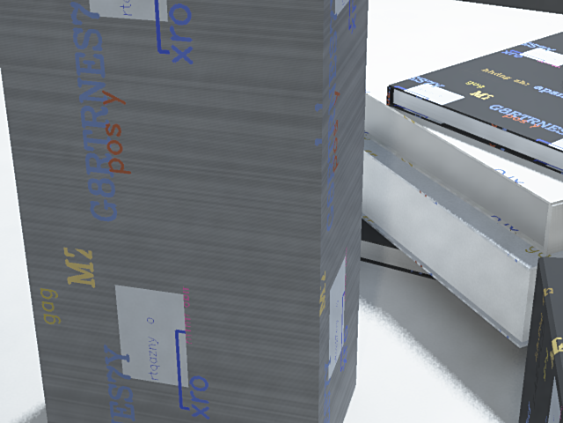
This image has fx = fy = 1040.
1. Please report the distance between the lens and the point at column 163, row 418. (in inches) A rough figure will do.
Approximately 13 inches.
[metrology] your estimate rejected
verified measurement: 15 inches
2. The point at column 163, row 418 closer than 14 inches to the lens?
Nope.
